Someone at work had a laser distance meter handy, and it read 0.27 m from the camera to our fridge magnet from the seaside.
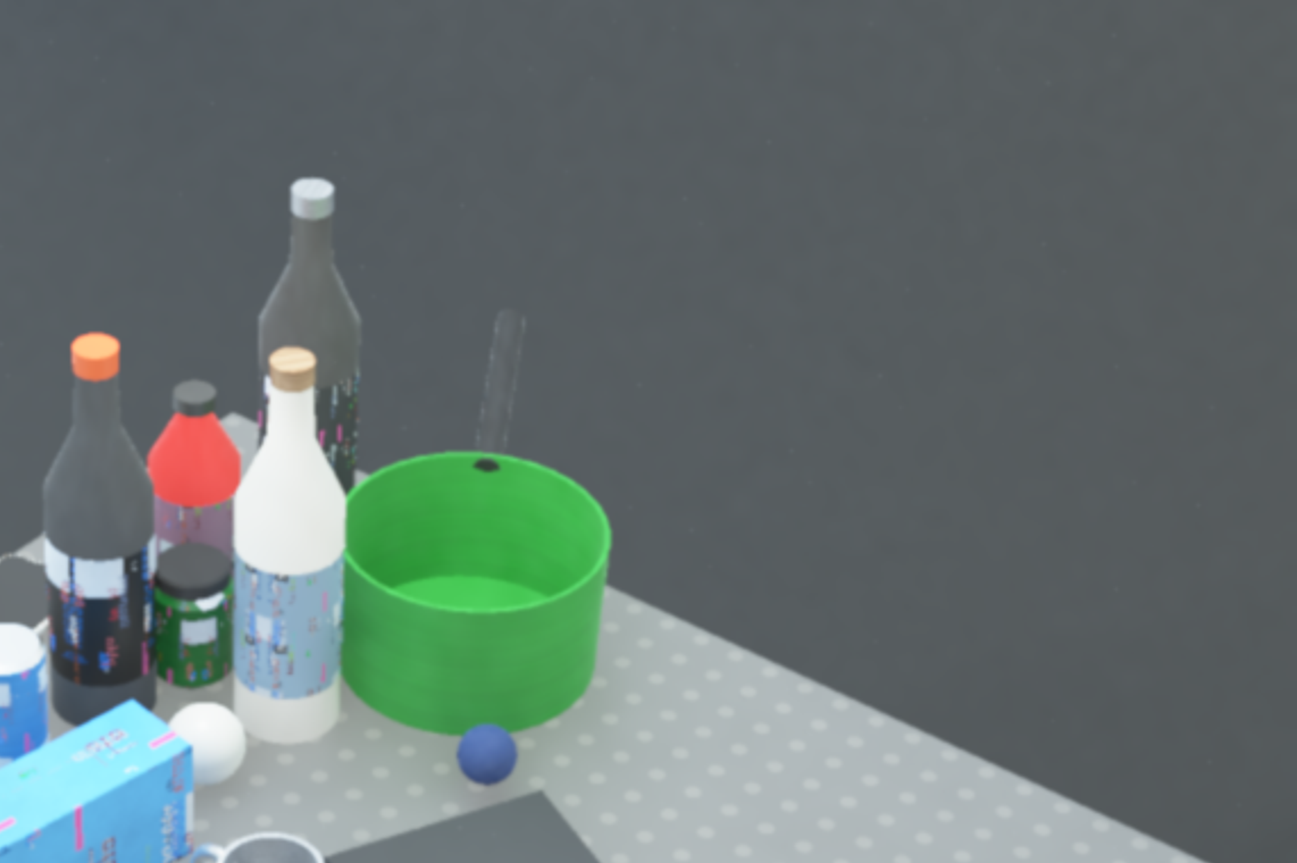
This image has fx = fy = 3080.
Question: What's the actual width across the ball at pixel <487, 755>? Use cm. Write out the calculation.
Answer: Distance from the camera ~ 216.2 cm
Endpoints: (466, 775), (508, 733)
Size in the image = sqrt((508 - 466)**2 + (775 - 733)**2) = 59 px
Real size = distance from the camera * size in the image / focal length = 216.2 * 59 / 3080 = 4.1 cm
